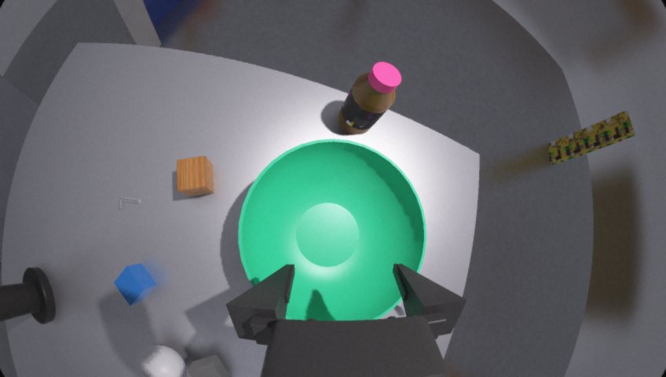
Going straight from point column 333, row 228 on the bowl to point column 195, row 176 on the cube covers 15.7 cm.
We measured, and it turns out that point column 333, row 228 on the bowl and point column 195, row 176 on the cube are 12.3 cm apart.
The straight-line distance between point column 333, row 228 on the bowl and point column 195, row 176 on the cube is 12.3 cm.
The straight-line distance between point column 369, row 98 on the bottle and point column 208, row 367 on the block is 26 cm.
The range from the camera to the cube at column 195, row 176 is 16.1 cm.
